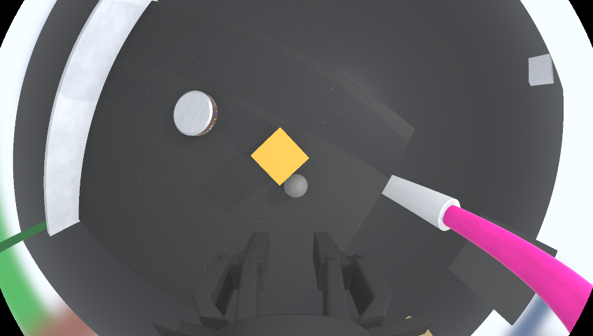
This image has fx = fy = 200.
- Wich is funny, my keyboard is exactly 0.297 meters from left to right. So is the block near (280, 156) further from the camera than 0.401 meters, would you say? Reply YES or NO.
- NO
